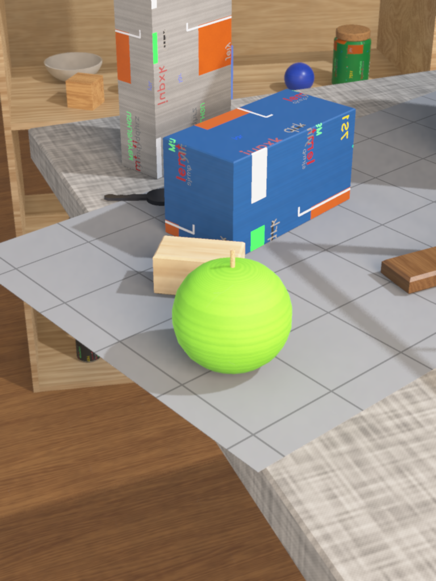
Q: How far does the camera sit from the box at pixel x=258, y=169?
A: Around 66 centimetres.
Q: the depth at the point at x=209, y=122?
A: Around 70 centimetres.
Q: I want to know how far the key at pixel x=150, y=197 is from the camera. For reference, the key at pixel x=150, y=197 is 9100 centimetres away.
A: About 75 centimetres, going by the photo. Is 9100 centimetres a typo?
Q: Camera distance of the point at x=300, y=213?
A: Around 72 centimetres.
